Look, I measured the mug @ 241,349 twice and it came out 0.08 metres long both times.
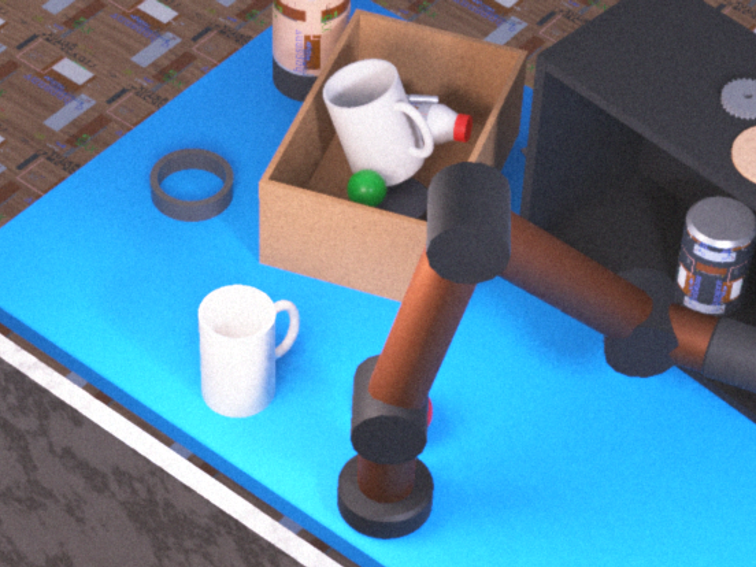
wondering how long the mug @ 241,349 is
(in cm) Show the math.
Physical span ≈ 8.0 cm (your figure)
No estimate is needed, so the answer is 8.0 cm.
